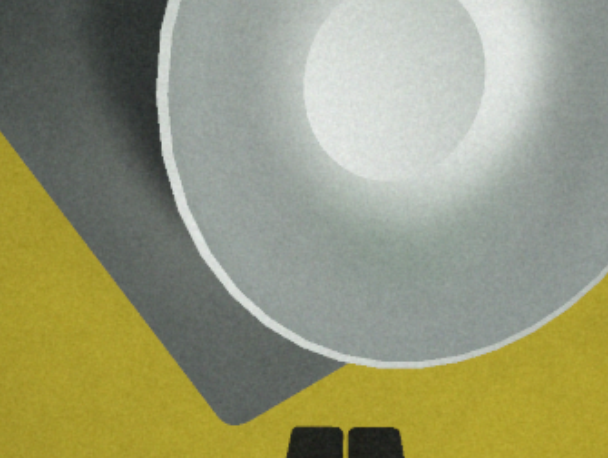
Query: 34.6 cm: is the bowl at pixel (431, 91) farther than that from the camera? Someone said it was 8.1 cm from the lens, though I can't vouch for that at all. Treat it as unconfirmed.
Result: no
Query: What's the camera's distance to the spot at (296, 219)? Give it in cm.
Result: about 26.9 cm
